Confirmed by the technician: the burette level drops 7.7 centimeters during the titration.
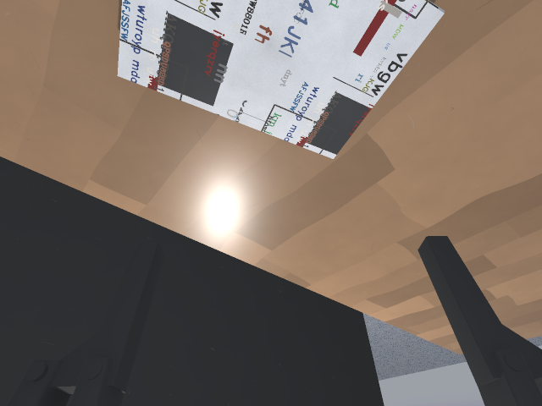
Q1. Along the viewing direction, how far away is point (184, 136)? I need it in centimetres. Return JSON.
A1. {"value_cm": 26}

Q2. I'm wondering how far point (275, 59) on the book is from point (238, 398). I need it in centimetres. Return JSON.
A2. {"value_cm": 61.9}

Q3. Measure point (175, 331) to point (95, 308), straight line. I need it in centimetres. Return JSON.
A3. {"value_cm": 15.1}

